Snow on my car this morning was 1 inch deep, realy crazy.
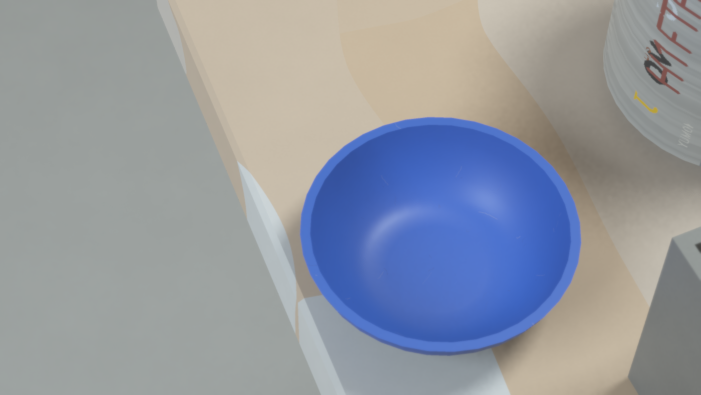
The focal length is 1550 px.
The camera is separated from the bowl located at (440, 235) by 19 inches.
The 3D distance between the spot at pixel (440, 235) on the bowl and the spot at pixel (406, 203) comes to 0.6 inches.
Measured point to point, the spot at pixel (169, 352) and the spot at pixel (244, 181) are 32.2 inches apart.
